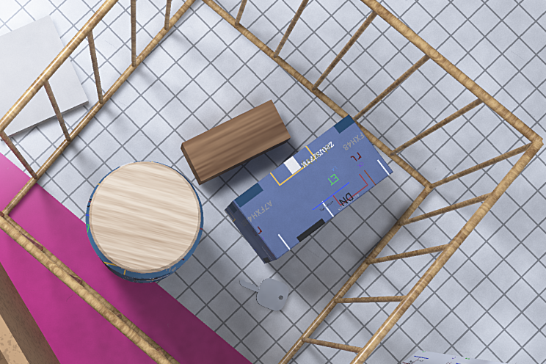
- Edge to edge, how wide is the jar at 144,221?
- roughly 8.6 cm
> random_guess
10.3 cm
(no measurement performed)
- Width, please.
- roughly 8.6 cm
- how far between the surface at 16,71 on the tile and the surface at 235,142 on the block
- roughly 20.9 cm
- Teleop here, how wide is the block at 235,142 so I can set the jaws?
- roughly 4 cm
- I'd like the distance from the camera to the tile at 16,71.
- roughly 76.9 cm
